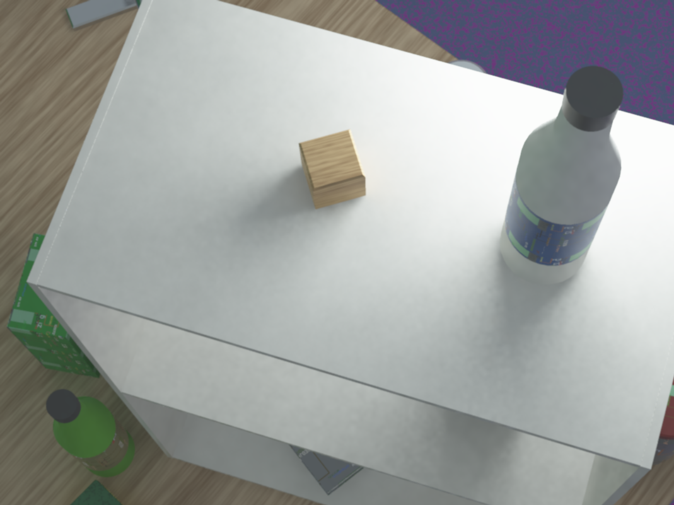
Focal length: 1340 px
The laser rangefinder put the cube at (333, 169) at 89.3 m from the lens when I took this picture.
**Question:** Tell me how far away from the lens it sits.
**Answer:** It looks closer to 89.3 centimetres, so I'd double-check that 89.3 m.

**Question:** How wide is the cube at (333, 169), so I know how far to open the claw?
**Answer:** I'd put it at 3.8 centimetres.

